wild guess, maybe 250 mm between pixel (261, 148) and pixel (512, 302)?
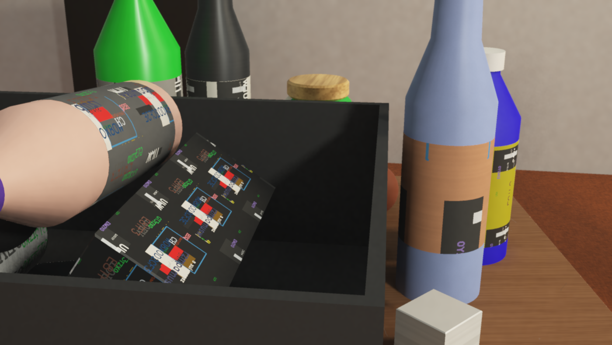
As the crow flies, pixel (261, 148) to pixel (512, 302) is 217 mm.
